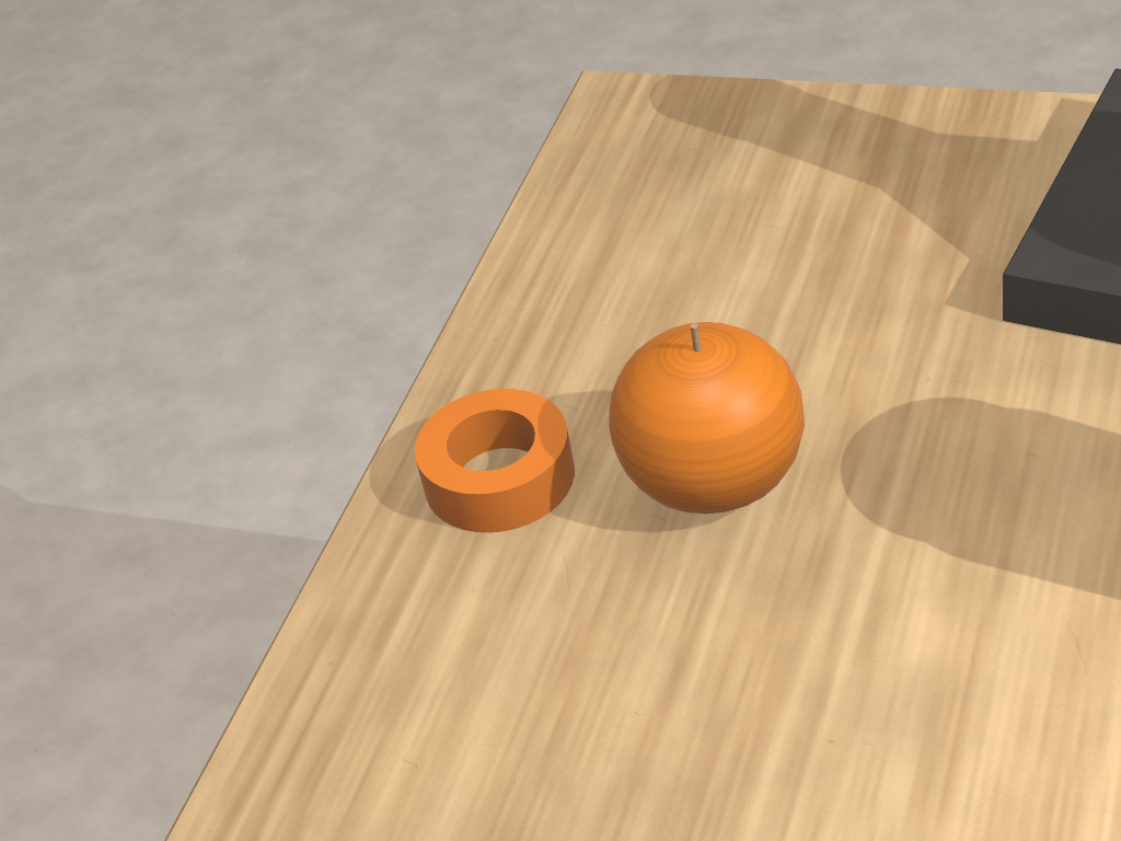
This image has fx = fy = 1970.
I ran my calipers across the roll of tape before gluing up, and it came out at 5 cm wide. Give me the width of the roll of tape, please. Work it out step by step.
True size = 5.0 cm (from the question)
No estimate is needed, so the answer is 5.0 cm.
